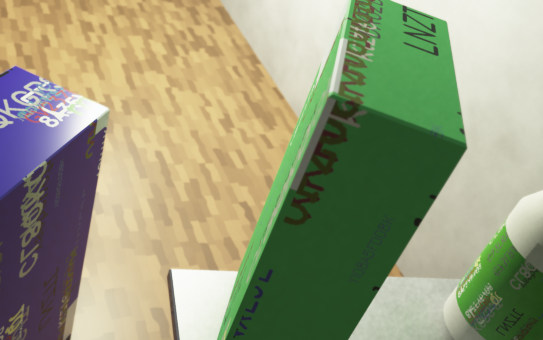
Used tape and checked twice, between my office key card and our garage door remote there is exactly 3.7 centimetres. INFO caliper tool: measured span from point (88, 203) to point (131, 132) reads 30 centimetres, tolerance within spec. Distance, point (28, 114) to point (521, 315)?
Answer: 26.2 centimetres
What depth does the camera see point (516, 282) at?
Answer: 29.1 centimetres
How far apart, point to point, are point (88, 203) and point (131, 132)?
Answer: 30 centimetres
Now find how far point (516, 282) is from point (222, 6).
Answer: 77.2 centimetres
